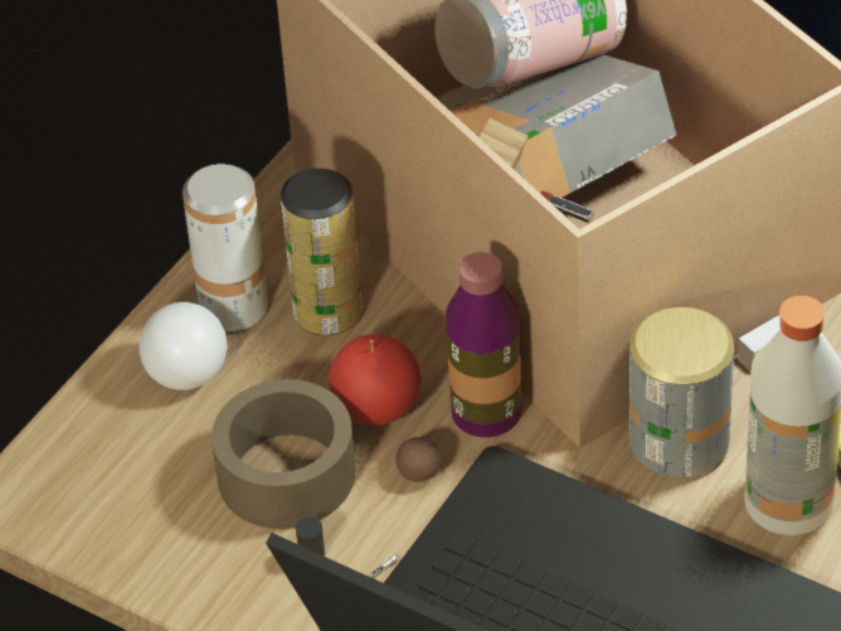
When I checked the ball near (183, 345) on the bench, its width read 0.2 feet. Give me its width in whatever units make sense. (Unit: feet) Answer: 0.2 feet wide.
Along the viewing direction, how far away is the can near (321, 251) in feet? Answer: 6.6 feet from the camera.
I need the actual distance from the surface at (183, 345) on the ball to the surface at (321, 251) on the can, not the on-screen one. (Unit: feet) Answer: I get 0.4 feet.
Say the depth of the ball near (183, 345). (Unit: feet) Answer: 6.6 feet from the camera.
